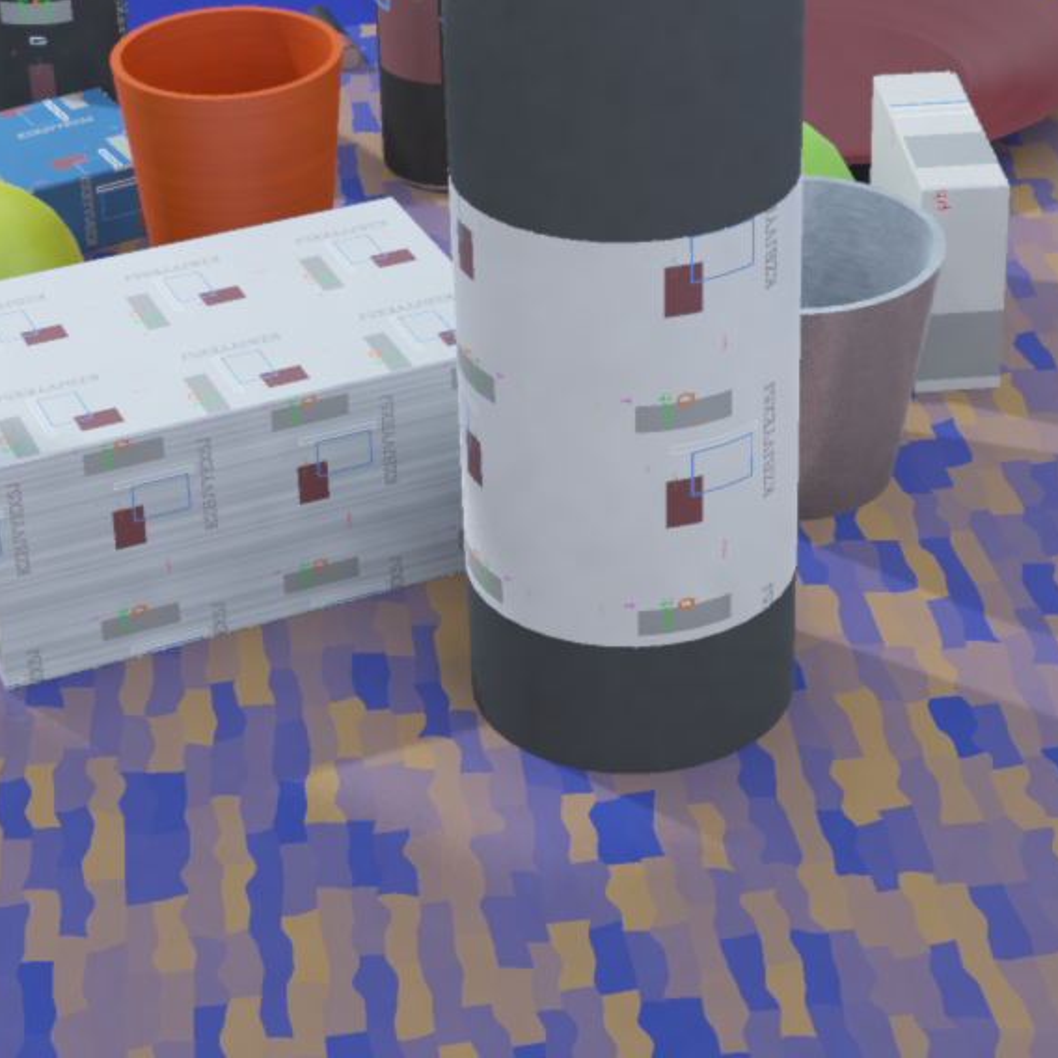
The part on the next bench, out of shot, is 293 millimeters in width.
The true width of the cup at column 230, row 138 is 68 millimeters.
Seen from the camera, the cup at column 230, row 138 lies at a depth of 974 millimeters.
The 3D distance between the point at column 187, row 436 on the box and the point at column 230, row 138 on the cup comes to 148 millimeters.
